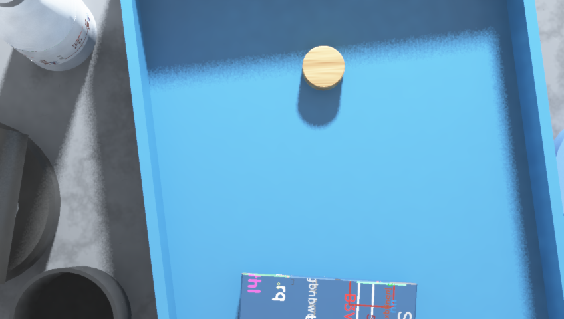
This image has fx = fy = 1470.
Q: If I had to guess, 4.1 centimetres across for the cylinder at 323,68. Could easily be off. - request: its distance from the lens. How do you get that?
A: Actual span ≈ 3.2 cm
Edge pixels: (302, 68), (344, 68)
Apparent span = 344 − 302 = 42 px
Depth = focal length × actual span ÷ apparent span = 1470 × 3.2 ÷ 42 = 112.0 cm
